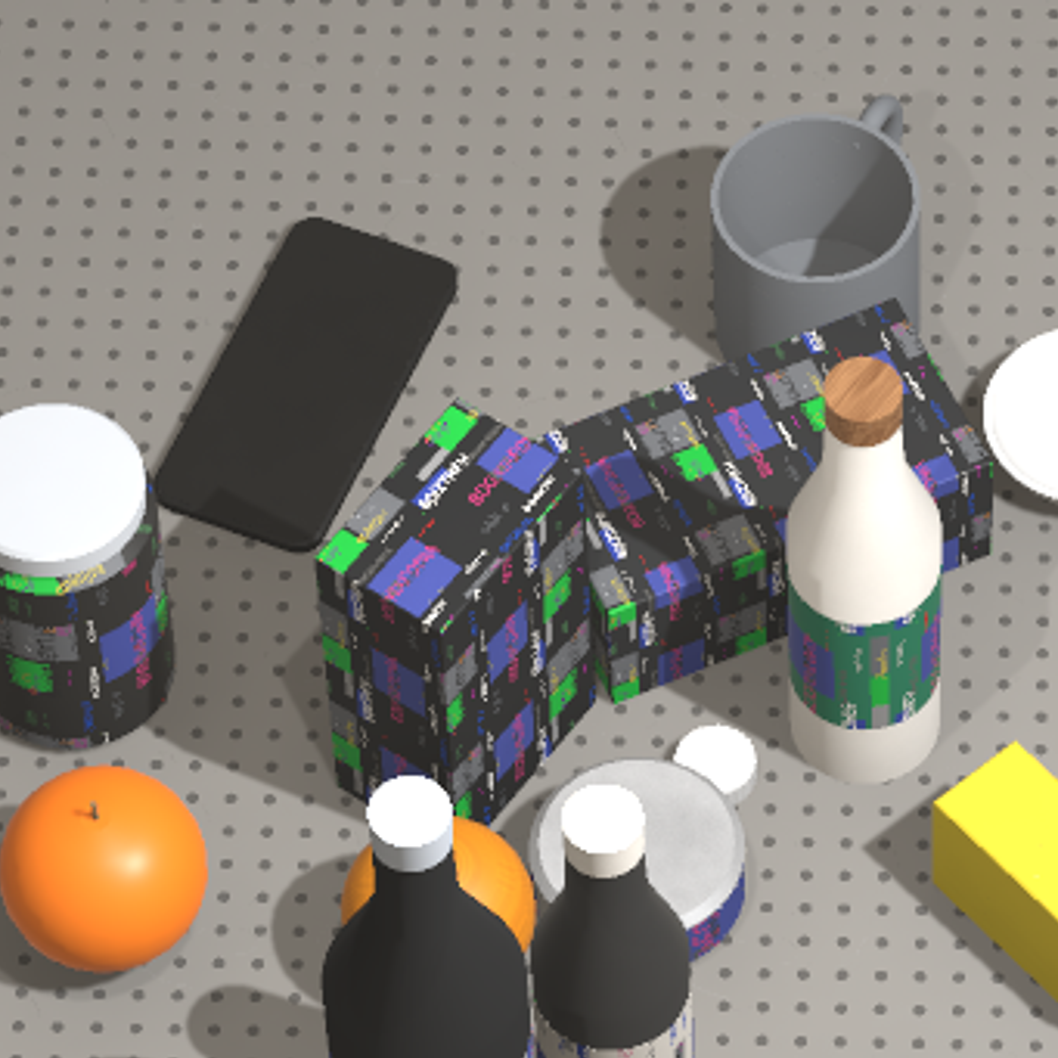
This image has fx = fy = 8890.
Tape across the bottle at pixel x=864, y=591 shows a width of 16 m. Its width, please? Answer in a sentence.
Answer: 16 m can't be right. It looks like about 0.06 m.
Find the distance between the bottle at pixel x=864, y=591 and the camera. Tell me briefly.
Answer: Somewhere near 3.43 m.
